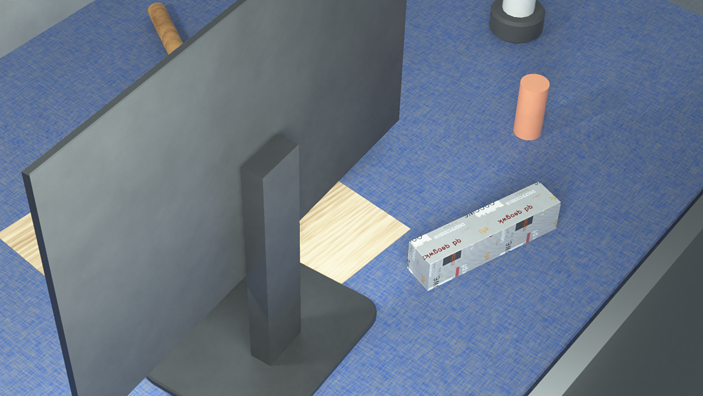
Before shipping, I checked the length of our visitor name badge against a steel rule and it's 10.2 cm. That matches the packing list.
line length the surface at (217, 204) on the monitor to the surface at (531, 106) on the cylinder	55.2 cm
